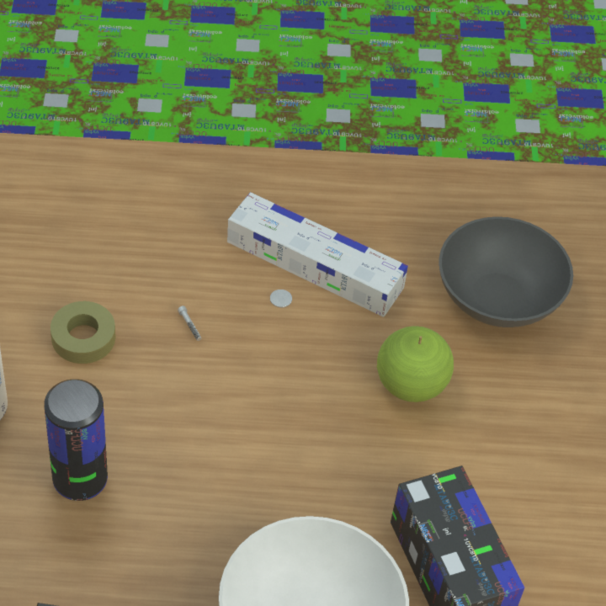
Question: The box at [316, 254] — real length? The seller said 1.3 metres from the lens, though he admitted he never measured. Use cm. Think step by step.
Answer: Distance from the camera ≈ 167.1 cm
Endpoints: (232, 214), (400, 293)
Span in the image = √((400 − 232)² + (293 − 214)²) = 186 px
Focal length ≈ 1600 px
Real span = distance from the camera × span in the image ÷ focal length = 167.1 × 186 ÷ 1600 = 19.4 cm
